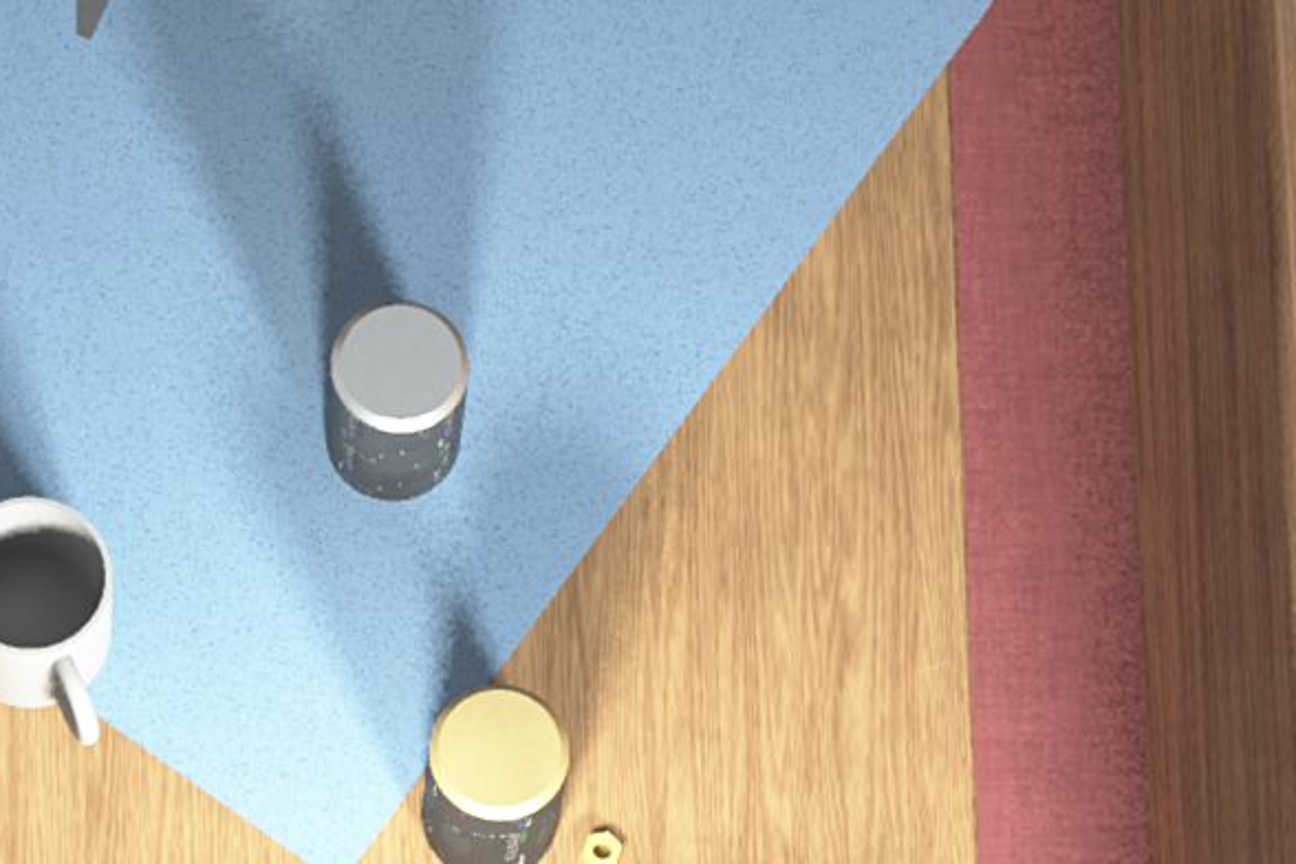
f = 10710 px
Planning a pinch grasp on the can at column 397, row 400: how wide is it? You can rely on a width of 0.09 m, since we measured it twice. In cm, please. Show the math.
True size = 9.0 cm (your figure)
Answer: 9.0 cm
